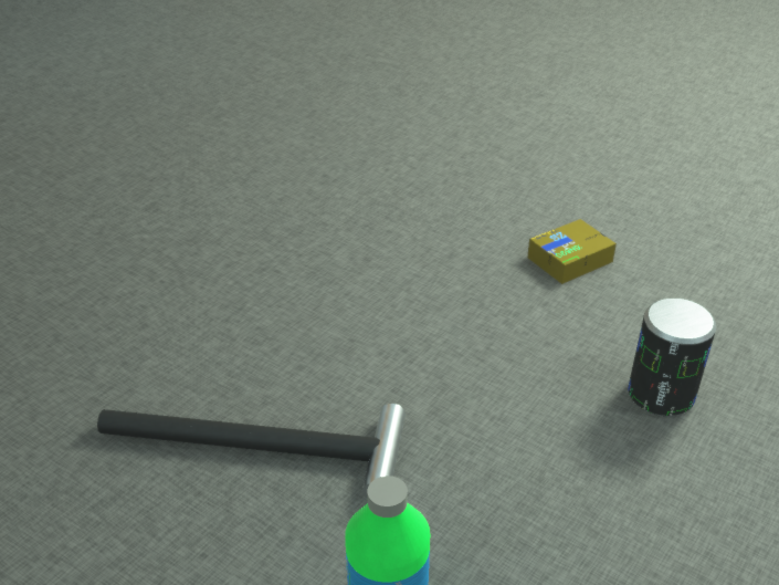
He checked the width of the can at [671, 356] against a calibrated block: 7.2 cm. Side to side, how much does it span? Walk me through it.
Physical size = 7.2 cm (from the question)
Answer: 7.2 cm
